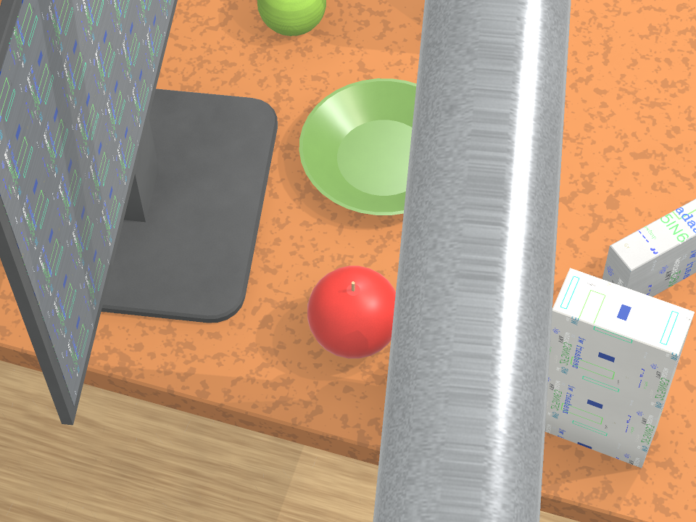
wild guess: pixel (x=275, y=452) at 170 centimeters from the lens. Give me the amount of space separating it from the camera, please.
212.3 centimeters
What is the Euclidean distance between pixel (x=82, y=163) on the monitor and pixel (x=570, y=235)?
44 centimeters
